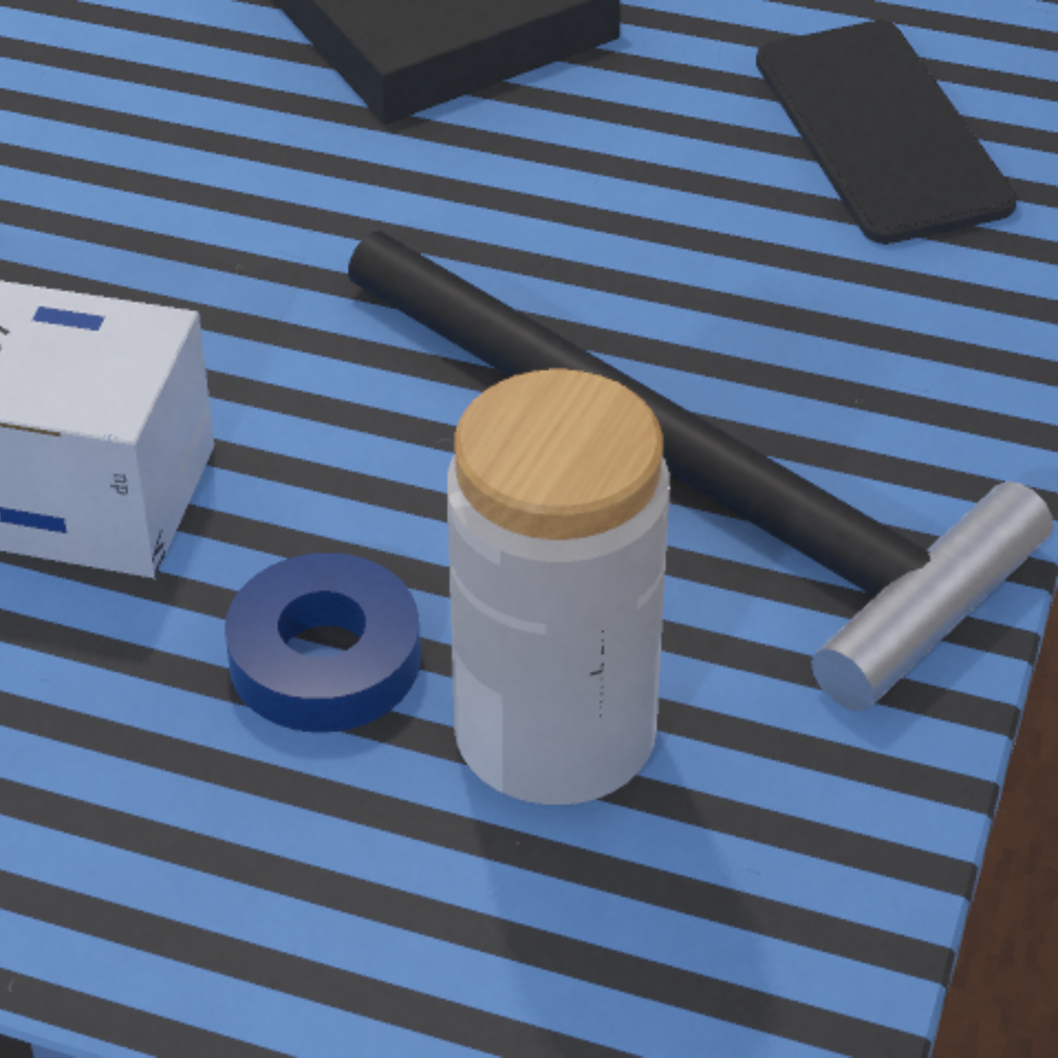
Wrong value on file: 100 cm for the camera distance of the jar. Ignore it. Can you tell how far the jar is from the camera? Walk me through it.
Real size: about 6.8 cm
Edge pixels: (450, 587), (662, 587)
Size in pixels = 662 - 450 = 212 px
Focal length: about 2670 px
Depth = focal length * real size / size in pixels = 2670 * 6.8 / 212 = 85.6 cm
